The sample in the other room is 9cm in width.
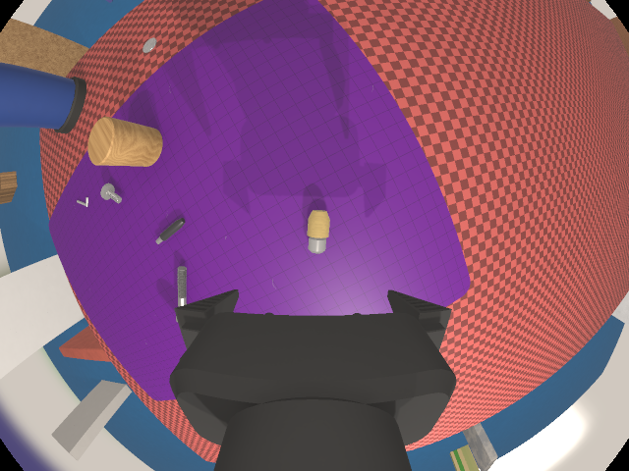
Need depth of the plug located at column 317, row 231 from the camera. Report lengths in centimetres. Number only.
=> 18.4
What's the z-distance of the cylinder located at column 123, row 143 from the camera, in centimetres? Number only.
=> 13.5
